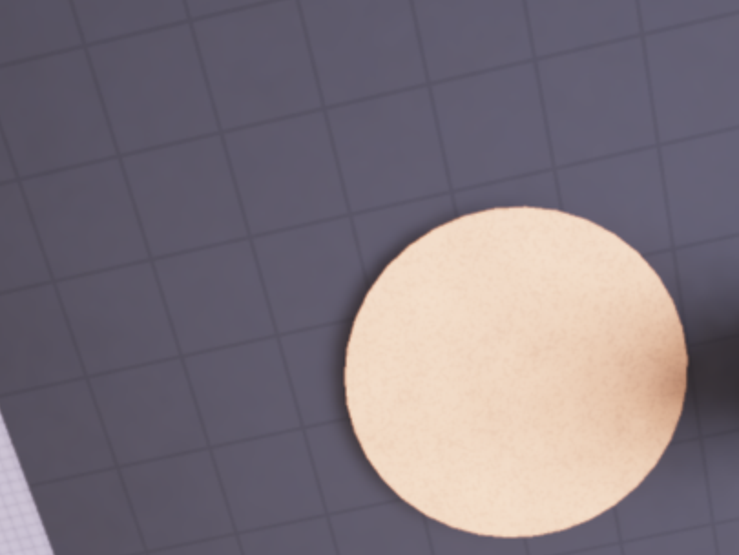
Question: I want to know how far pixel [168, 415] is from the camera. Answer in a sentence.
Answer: The camera is separated from pixel [168, 415] by 8 inches.

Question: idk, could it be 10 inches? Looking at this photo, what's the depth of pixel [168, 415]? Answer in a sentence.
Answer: Pixel [168, 415] is at a depth of 8 inches.

